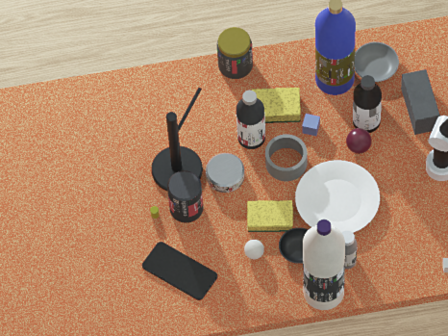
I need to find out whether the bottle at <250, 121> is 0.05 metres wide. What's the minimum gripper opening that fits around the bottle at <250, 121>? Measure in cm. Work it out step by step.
Depth ~ 550.0 cm
Edges: (236, 120), (264, 119)
Size in pixels = sqrt((264 - 236)**2 + (120 - 119)**2) = 28 px
Focal length ~ 2520 px
True size = depth * size in pixels / focal length = 550.0 * 28 / 2520 = 6.1 cm
